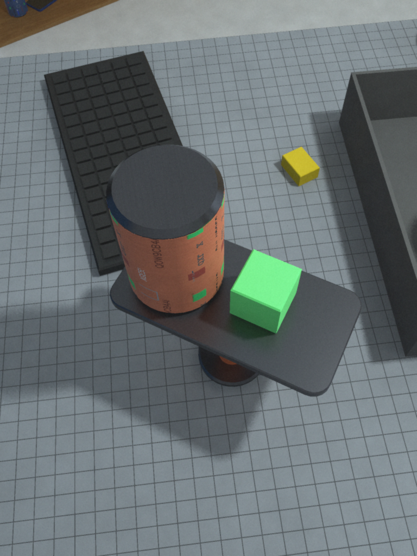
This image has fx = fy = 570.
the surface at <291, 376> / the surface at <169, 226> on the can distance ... 5.8 in
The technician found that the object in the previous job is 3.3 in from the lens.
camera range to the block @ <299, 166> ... 24.8 in
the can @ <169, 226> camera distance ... 13.4 in
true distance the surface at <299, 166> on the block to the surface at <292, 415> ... 10.8 in
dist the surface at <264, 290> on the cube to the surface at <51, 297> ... 10.5 in
